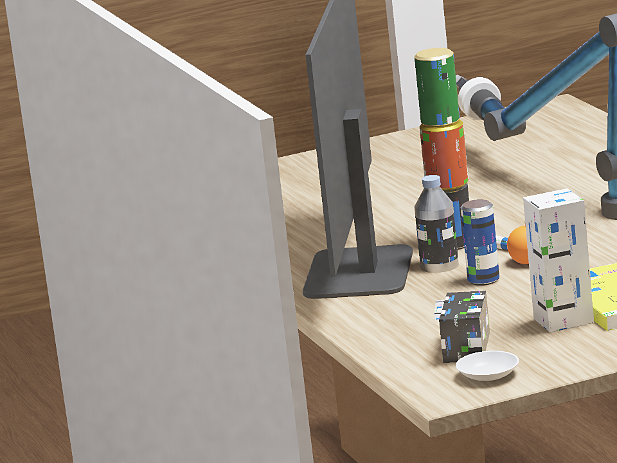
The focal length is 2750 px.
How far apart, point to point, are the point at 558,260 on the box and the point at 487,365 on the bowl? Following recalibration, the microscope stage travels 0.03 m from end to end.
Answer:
It comes to 0.21 m.
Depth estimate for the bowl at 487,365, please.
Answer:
Maybe 4.17 m.
